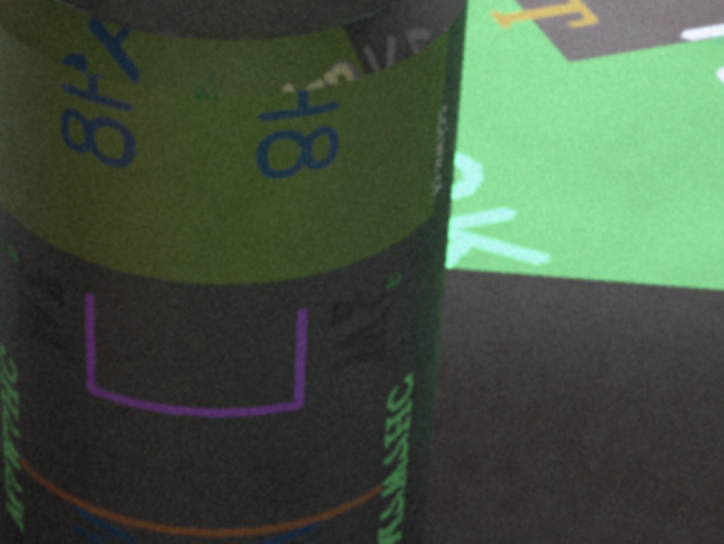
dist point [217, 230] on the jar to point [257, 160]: 1.2 cm
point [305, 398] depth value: 34.8 cm
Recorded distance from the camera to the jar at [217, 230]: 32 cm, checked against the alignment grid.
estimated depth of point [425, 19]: 32.2 cm
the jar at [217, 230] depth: 32 cm
